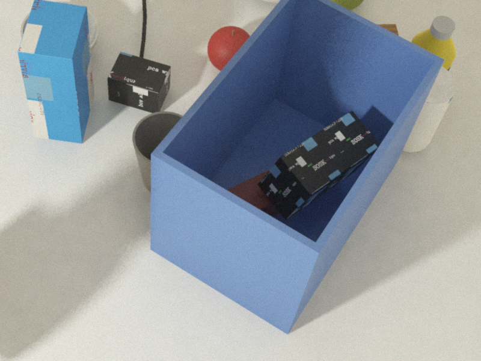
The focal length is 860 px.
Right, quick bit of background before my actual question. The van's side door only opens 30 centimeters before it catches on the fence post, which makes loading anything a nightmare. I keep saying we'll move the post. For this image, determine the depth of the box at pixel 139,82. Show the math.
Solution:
Real size: about 8.3 cm
Opposite edges: (109, 74), (167, 91)
Apparent size = sqrt((167 - 109)^2 + (91 - 74)^2) = 60 px
Distance from the camera = focal length * real size / apparent size = 860 * 8.3 / 60 = 119.0 cm
